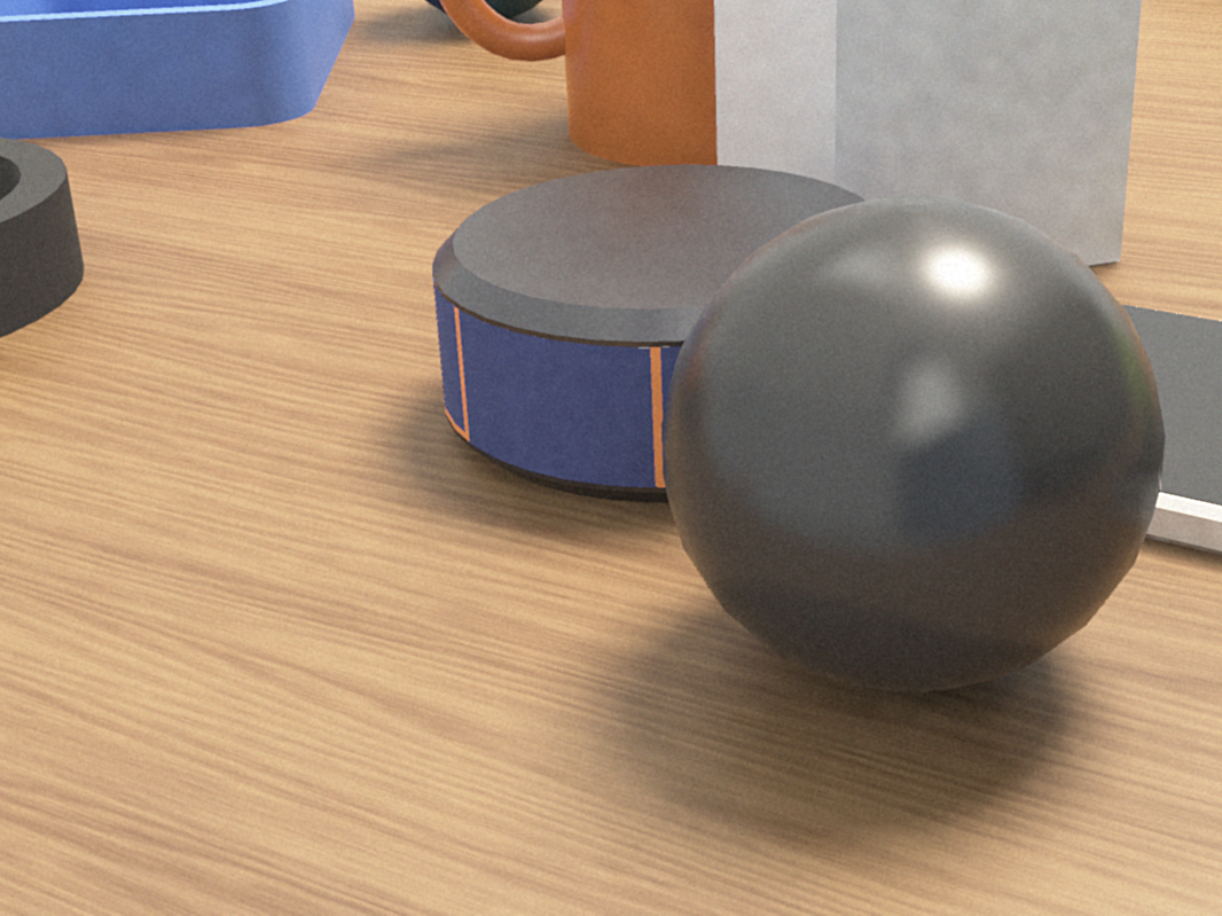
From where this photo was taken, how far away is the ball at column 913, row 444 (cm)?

~21.8 centimetres.

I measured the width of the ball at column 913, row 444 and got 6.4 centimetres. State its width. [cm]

6.4 centimetres.

